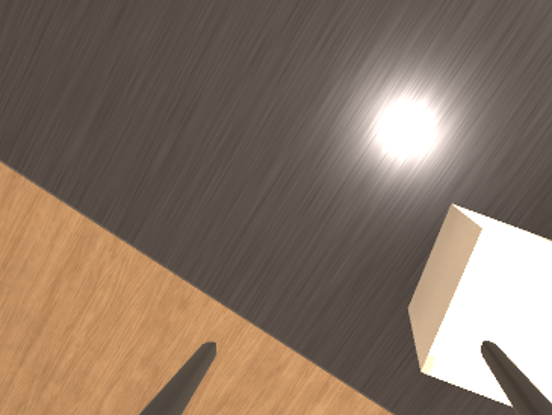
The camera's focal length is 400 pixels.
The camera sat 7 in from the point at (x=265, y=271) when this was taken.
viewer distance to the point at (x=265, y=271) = 7 in
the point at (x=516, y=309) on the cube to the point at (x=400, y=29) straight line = 4 in
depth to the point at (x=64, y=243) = 50 in
